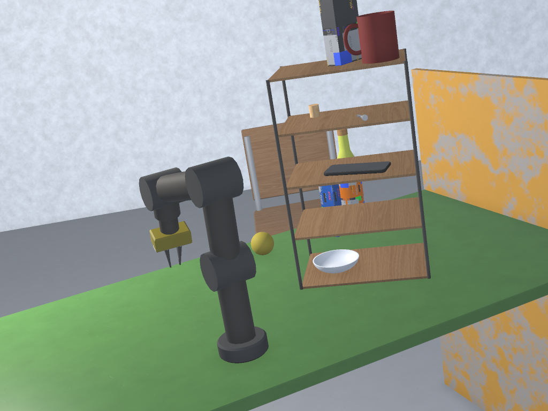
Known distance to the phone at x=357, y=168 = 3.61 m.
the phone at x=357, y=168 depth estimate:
3.61 m.
